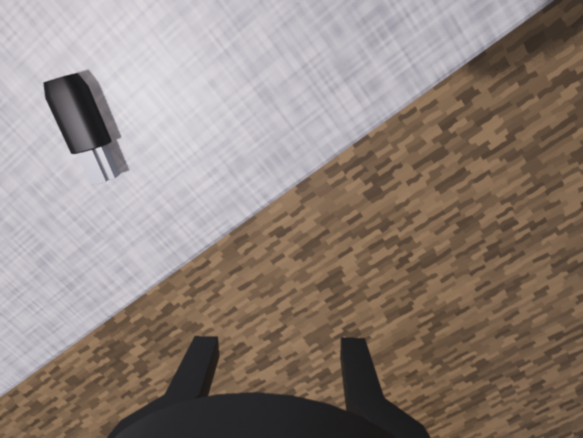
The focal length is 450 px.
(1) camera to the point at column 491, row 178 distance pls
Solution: Looks like 0.934 m.
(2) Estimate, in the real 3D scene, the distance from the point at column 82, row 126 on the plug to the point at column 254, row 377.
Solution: Roughly 1.069 m in a straight line.
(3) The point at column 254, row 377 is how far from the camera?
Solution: It's roughly 1.156 m from the lens.
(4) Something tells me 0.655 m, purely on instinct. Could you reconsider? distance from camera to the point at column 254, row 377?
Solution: That's 1.156 m.
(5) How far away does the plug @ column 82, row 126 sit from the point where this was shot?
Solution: About 0.186 m.
